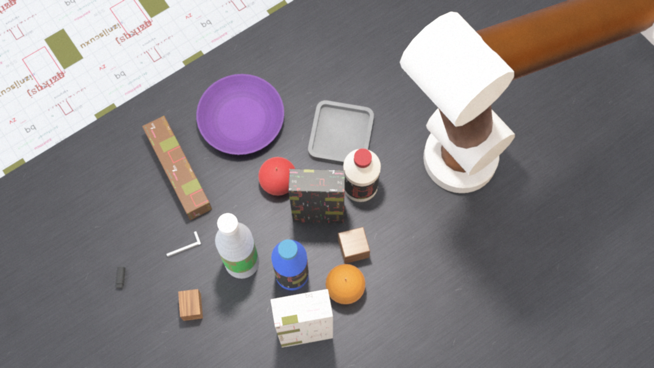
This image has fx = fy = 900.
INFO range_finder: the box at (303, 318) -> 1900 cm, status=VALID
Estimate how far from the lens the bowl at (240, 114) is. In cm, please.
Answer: Roughly 165.3 cm.
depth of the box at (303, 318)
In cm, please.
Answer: I think there's been a mix-up: it looks like 133.7 cm, not 1900 cm.
